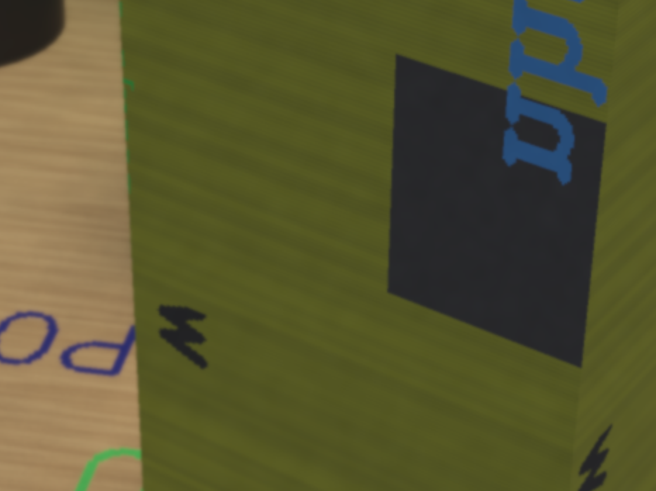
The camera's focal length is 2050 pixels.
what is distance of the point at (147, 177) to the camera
It's roughly 0.302 m from the lens.

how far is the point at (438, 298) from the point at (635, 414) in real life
Approximately 0.037 m.

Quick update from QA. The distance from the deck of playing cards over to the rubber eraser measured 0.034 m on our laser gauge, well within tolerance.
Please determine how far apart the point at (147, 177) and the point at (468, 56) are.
It comes to 0.064 m.

